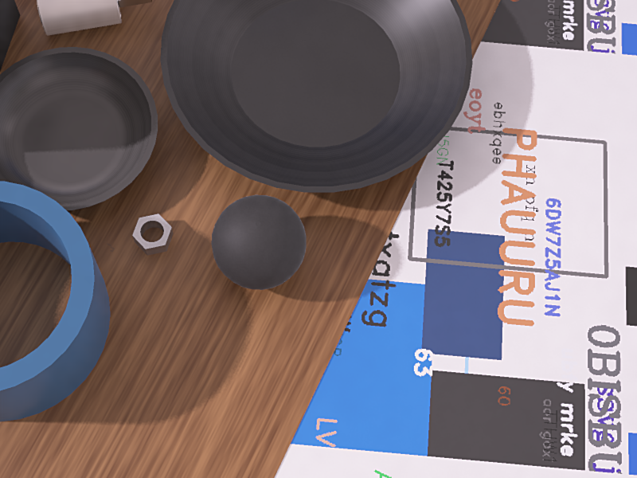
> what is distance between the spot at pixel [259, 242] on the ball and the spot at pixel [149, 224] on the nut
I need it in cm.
About 6.8 cm
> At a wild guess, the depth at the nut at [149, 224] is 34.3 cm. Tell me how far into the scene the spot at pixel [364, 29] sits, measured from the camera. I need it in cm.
About 58 cm
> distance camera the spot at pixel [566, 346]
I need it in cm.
About 52.6 cm
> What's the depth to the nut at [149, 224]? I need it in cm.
About 53.6 cm
